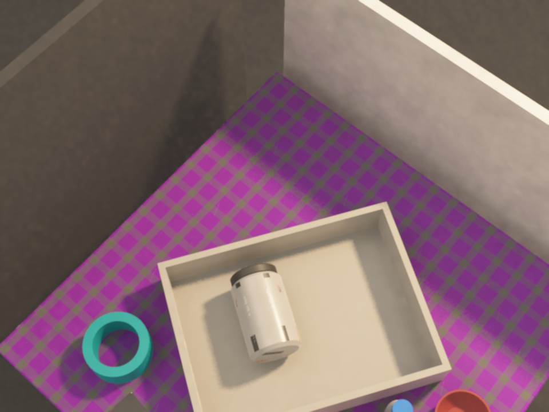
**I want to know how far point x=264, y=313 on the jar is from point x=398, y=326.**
Just about 0.24 m.

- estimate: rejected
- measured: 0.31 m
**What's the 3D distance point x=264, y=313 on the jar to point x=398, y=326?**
It's 0.31 m.

